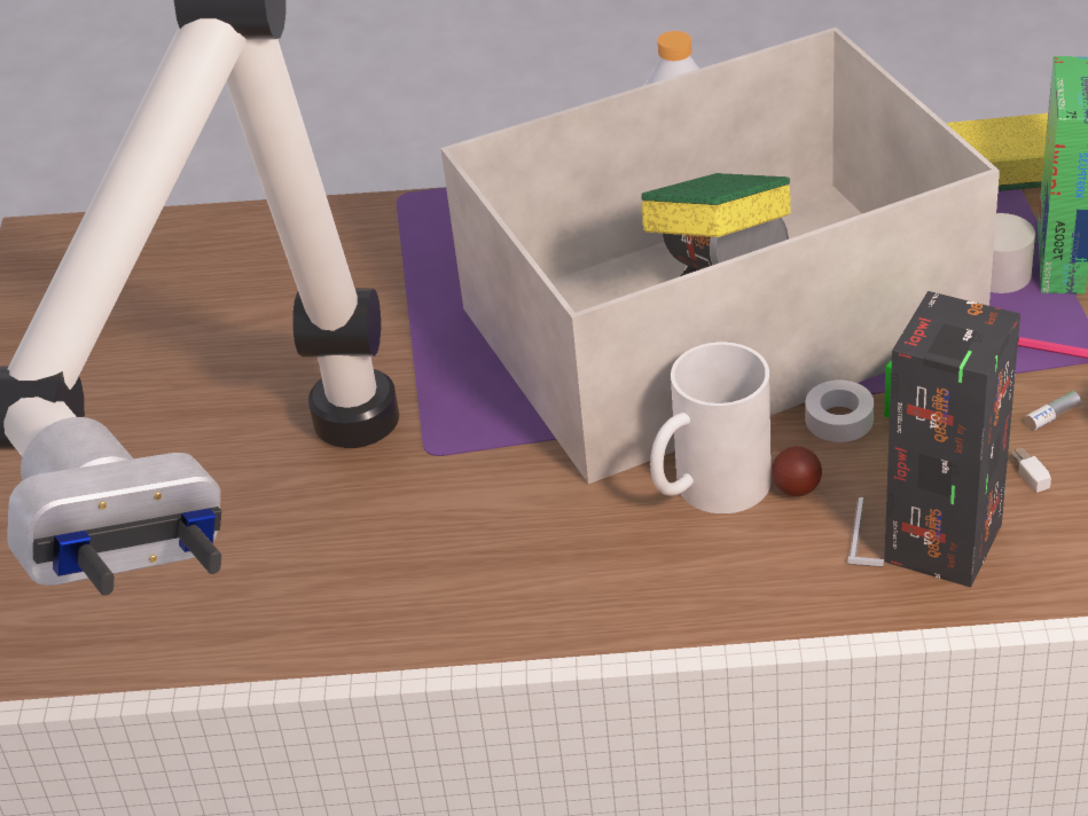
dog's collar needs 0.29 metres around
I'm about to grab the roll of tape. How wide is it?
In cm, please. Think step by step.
Distance from the camera ≈ 164.8 cm
Endpoints: (805, 411), (873, 411)
Apparent span = 873 - 805 = 68 px
Focal length ≈ 2030 px
Physical span = distance from the camera * apparent span / focal length = 164.8 * 68 / 2030 = 5.5 cm
